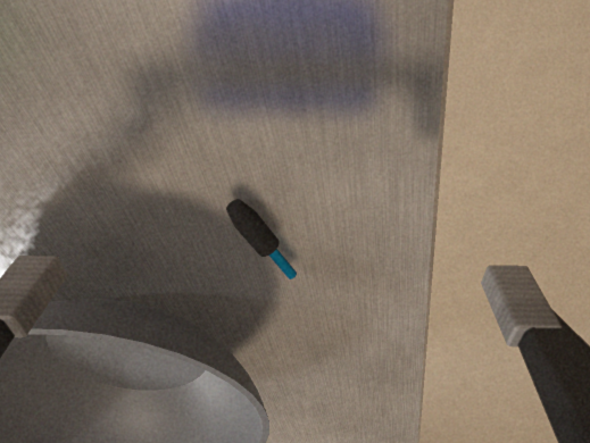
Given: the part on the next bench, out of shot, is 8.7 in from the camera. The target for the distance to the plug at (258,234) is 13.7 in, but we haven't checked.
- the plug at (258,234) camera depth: 5.5 in
